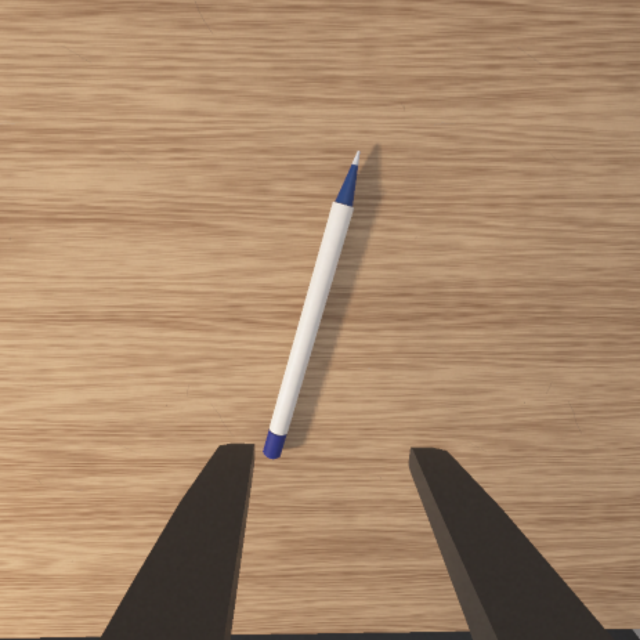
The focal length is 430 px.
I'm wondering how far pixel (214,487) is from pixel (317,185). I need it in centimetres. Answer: 13.8 cm
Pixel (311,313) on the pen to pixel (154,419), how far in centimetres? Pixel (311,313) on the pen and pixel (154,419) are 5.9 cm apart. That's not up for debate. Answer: 5.9 cm
